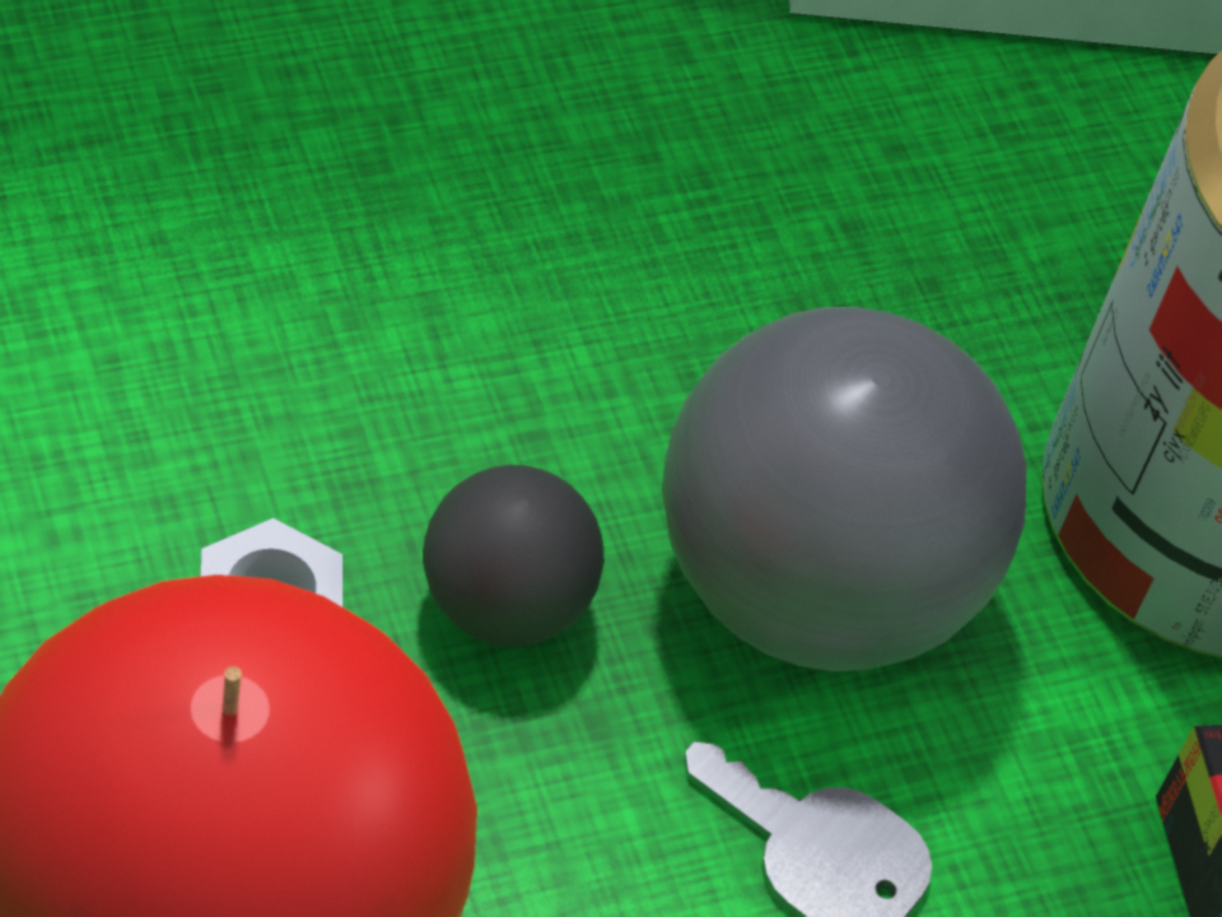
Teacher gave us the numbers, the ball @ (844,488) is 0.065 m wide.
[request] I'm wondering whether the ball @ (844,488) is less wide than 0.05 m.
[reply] no
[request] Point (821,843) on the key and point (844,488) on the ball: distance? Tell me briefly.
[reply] 0.069 m
